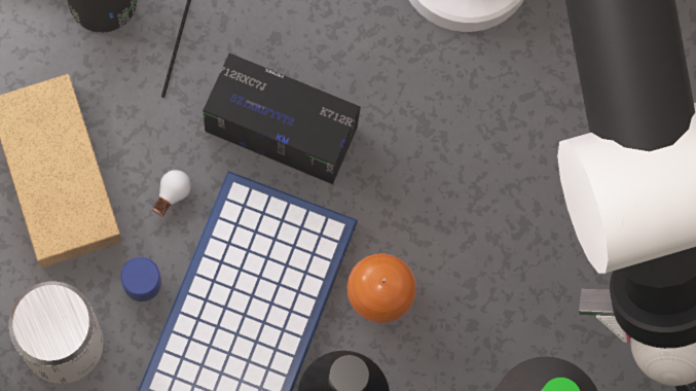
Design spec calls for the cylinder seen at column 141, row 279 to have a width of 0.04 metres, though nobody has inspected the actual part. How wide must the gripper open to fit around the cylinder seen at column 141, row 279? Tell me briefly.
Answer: Around 0.03 metres, I'd say.
